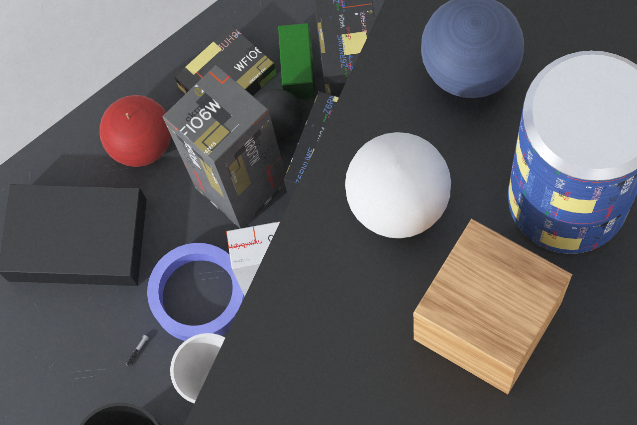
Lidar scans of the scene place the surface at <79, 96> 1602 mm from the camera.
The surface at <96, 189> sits 1167 mm from the camera.
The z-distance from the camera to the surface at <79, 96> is 1602 mm.
